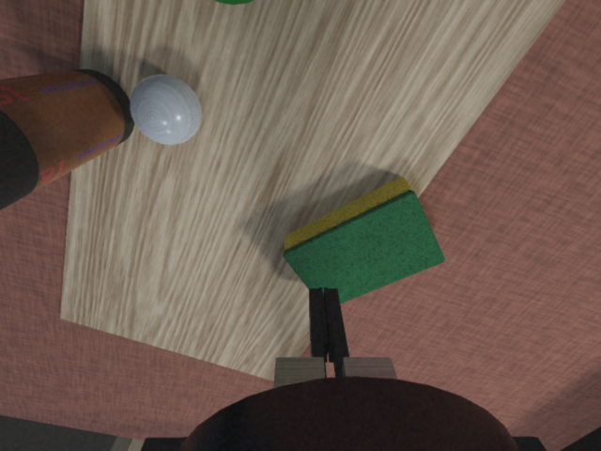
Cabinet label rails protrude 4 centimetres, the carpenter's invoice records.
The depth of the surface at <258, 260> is 29.1 centimetres.
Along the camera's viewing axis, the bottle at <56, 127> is 15.5 centimetres out.
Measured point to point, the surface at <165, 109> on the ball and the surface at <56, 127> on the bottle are 5.4 centimetres apart.
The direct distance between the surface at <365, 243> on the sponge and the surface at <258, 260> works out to 10.5 centimetres.
